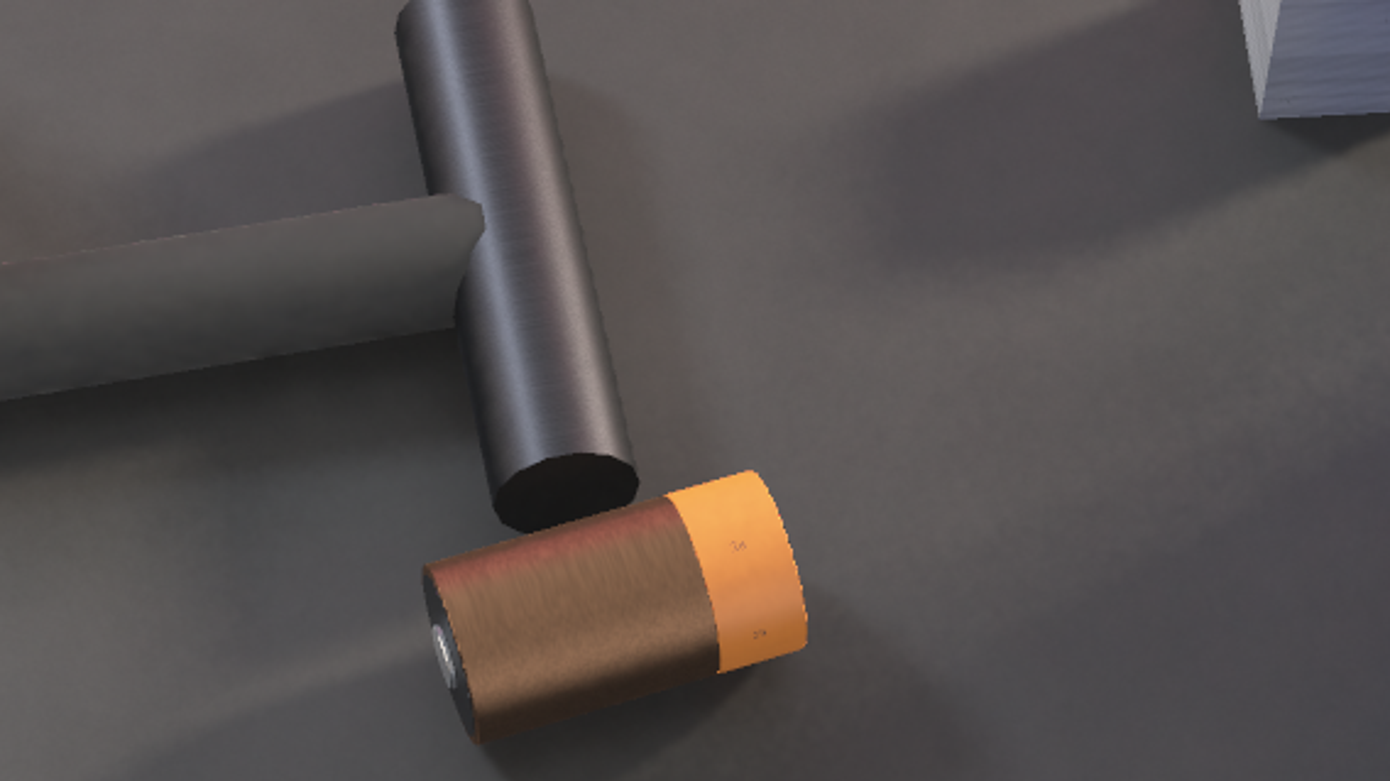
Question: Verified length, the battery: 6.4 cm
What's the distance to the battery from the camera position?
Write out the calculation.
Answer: Real size ≈ 6.4 cm (your figure)
Endpoints: (438, 658), (792, 553)
Apparent size = √((792 - 438)² + (658 - 553)²) = 369 px
Focal length ≈ 4410 px
Depth = focal length · real size / apparent size = 4410 · 6.4 / 369 = 76.5 cm
